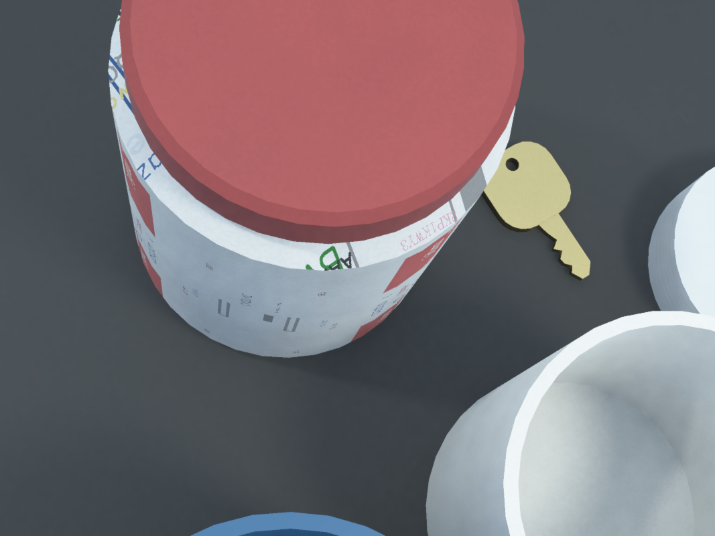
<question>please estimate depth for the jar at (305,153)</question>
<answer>200 millimetres</answer>
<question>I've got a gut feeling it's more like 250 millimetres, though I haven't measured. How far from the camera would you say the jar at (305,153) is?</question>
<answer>200 millimetres</answer>
